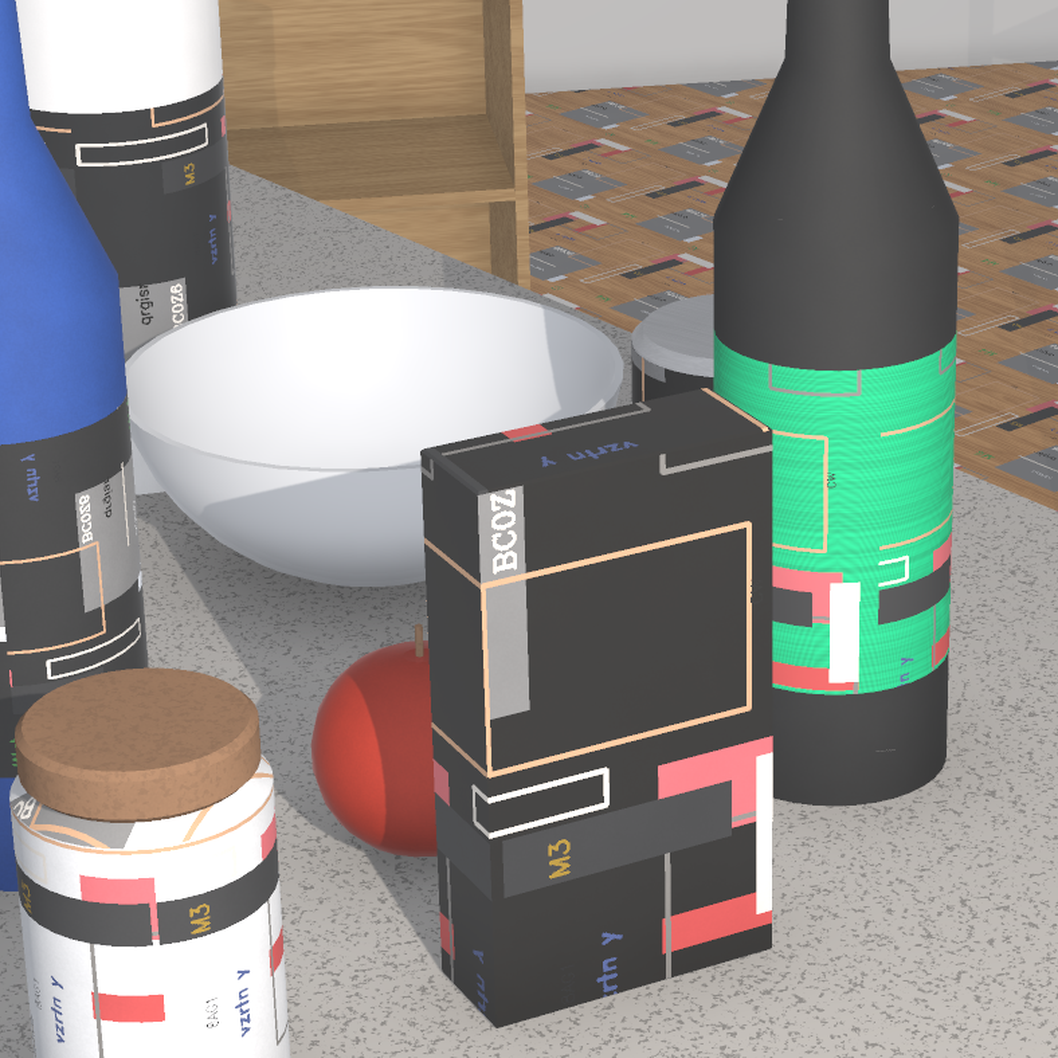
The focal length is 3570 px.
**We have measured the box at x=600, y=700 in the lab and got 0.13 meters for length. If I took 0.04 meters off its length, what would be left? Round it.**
0.09 meters

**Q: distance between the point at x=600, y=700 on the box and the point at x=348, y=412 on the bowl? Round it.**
approximately 0.31 meters

